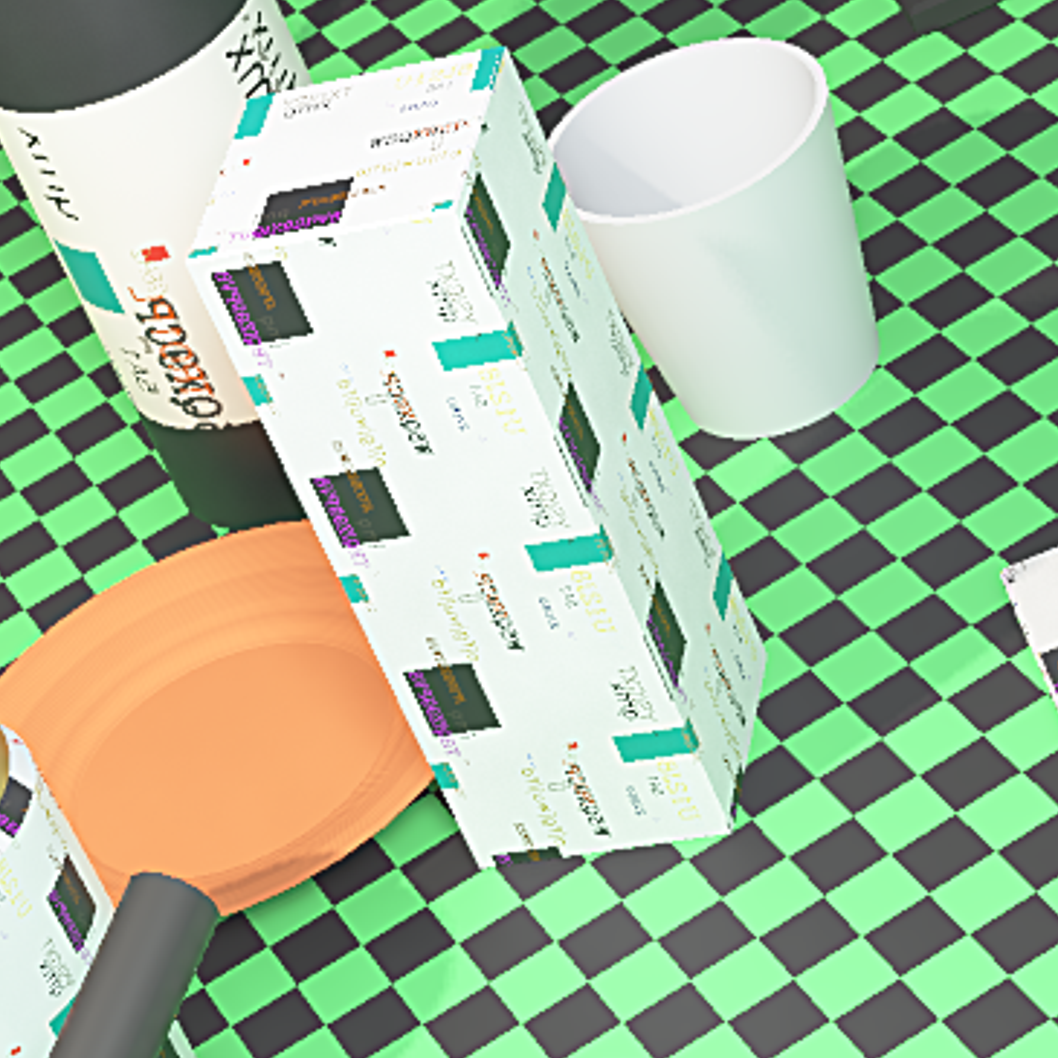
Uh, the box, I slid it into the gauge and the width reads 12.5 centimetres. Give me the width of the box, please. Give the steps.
Actual size = 12.5 cm (given)
So the width is 12.5 cm.
